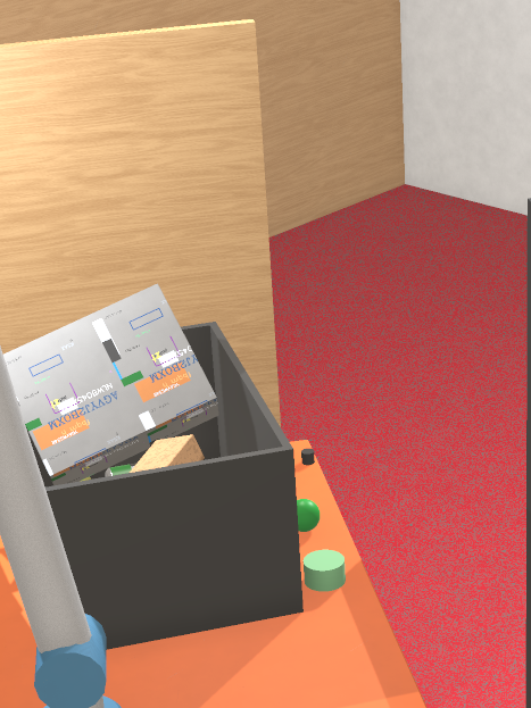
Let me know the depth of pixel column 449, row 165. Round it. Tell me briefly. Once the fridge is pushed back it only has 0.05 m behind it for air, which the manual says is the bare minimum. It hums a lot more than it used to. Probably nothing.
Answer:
Roughly 6.2 m from the viewpoint.
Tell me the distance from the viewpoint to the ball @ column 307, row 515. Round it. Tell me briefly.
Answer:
Somewhere near 2.3 m.
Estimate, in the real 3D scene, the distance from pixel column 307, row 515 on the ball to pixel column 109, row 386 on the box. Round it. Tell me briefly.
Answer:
Around 0.3 m, point to point.
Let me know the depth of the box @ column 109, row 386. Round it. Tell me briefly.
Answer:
Approximately 2.2 m.
